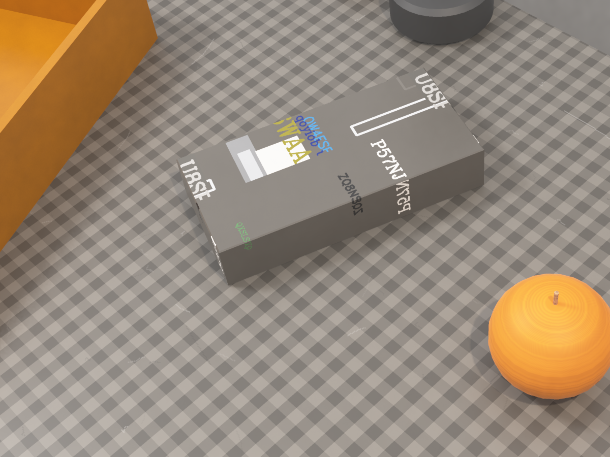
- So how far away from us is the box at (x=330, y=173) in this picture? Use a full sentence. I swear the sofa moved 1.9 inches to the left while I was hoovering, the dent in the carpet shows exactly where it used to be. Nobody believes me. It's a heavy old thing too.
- Seen from the camera, the box at (x=330, y=173) lies at a depth of 27.9 inches.
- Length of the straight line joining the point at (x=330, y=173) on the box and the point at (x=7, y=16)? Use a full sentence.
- The 3D distance between the point at (x=330, y=173) on the box and the point at (x=7, y=16) comes to 14.5 inches.
